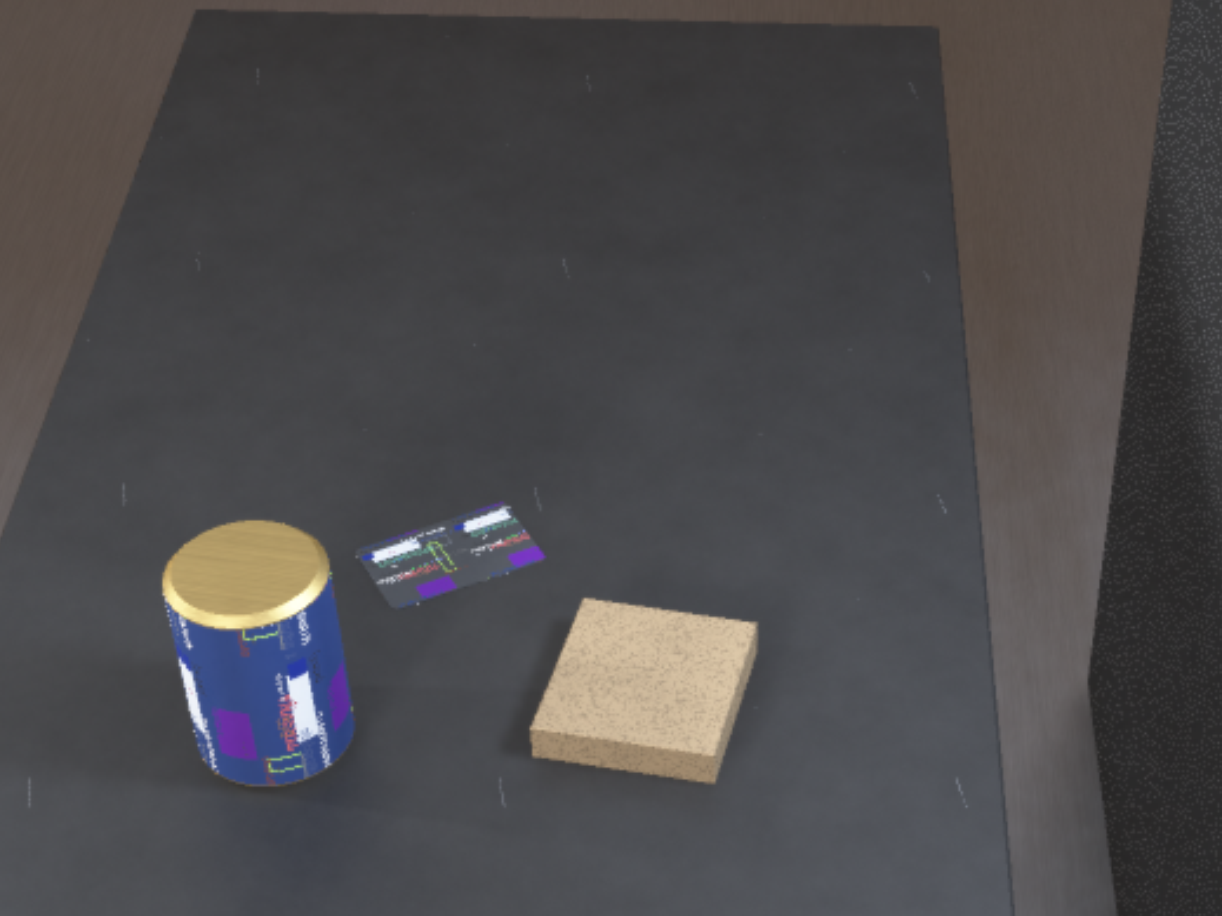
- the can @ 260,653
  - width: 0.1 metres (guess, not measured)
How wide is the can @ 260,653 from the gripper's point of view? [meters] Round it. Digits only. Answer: 0.07
